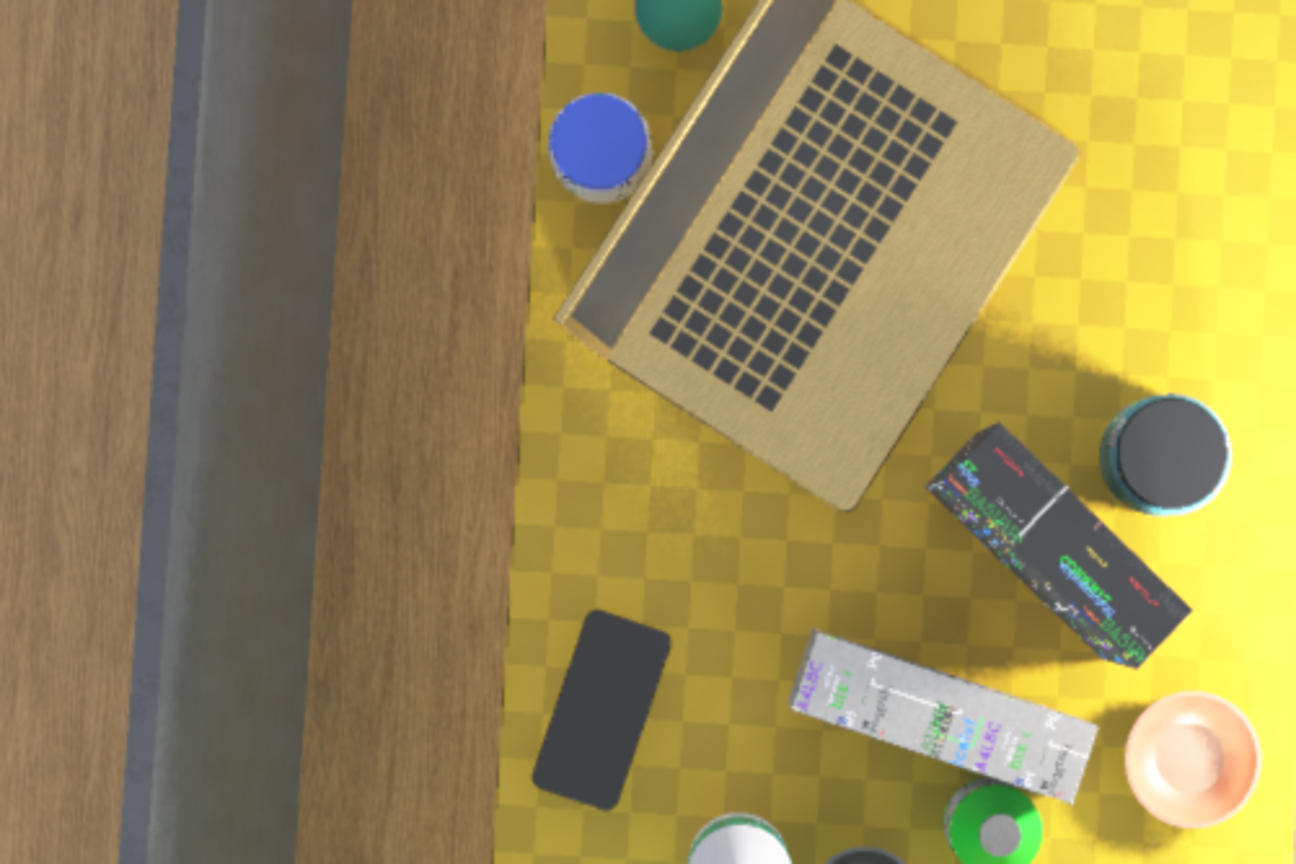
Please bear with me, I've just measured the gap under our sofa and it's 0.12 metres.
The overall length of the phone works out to 0.14 metres.
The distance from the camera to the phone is 3.36 metres.
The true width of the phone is 0.07 metres.
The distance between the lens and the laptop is 3.39 metres.
